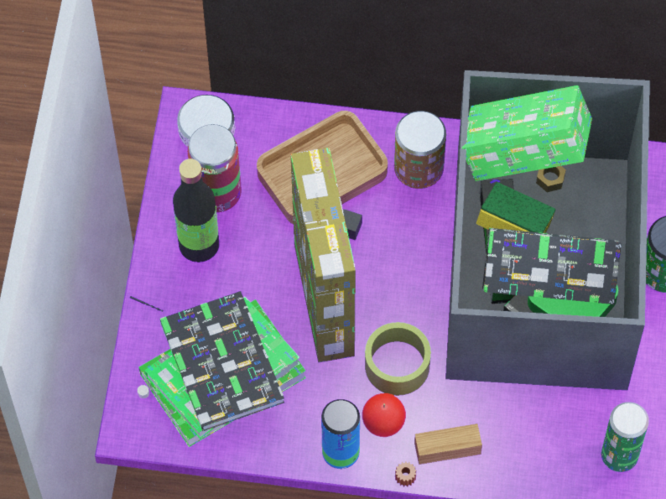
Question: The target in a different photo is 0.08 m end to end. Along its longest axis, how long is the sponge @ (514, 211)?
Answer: 0.1 m, roughly.

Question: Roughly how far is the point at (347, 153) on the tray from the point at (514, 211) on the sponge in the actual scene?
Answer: Just about 0.29 m.

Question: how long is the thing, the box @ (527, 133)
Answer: I make the box @ (527, 133) about 0.18 m.

